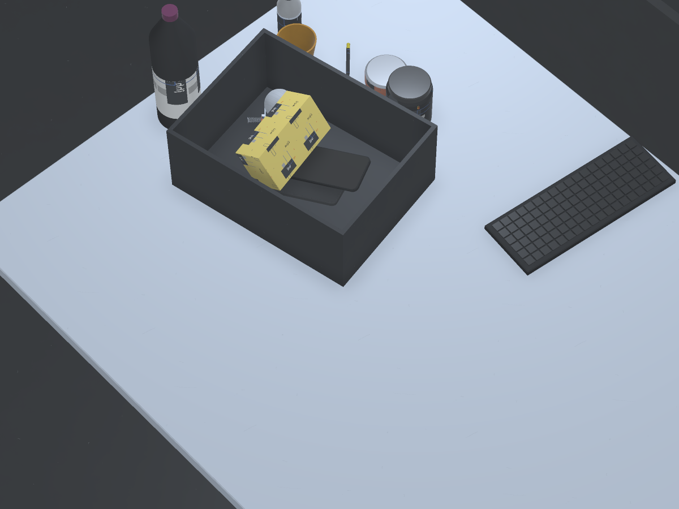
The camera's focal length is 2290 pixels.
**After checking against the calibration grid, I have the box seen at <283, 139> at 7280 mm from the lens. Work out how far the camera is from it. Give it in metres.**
The camera is 7.28 m from the box seen at <283, 139>.

